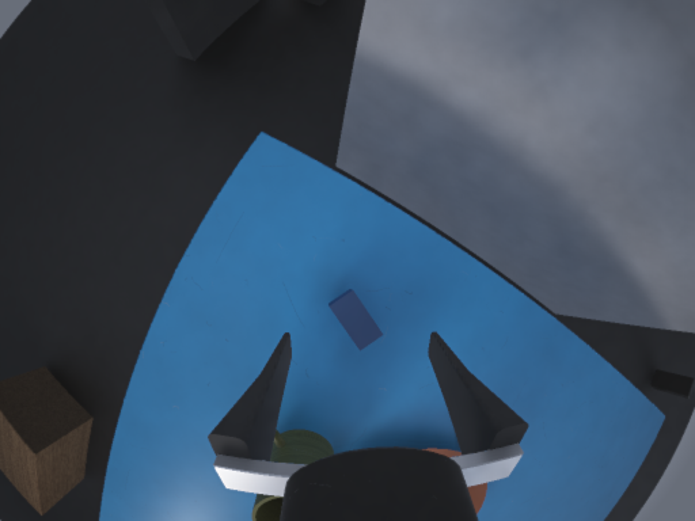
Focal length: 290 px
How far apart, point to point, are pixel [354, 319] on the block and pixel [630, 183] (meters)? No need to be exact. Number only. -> 0.45
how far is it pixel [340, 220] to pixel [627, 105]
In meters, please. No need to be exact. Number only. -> 0.38
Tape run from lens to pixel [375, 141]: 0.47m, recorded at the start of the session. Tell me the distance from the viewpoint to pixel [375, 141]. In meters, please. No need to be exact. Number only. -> 0.47
